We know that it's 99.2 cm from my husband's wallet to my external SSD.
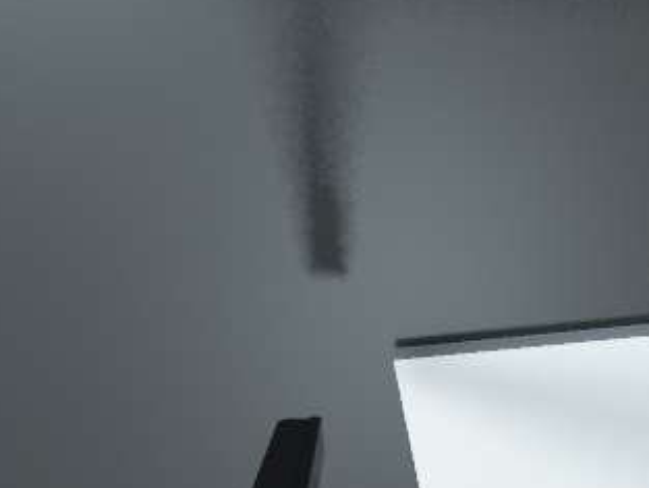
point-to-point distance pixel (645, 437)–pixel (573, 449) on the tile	1.5 cm
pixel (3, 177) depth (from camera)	15.3 cm
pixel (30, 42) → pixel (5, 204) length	3.3 cm
